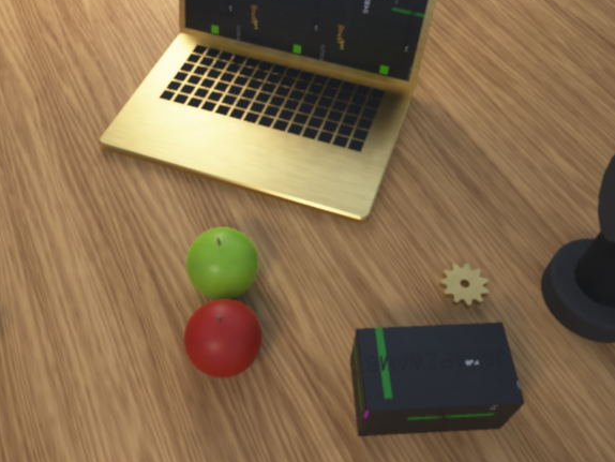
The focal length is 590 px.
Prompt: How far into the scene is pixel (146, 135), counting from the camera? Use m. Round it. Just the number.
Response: 0.7

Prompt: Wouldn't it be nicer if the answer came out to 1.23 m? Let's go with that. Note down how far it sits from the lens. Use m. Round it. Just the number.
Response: 0.7

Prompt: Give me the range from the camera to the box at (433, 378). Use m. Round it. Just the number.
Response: 0.47

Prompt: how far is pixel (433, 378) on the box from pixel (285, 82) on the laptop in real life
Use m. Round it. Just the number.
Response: 0.44

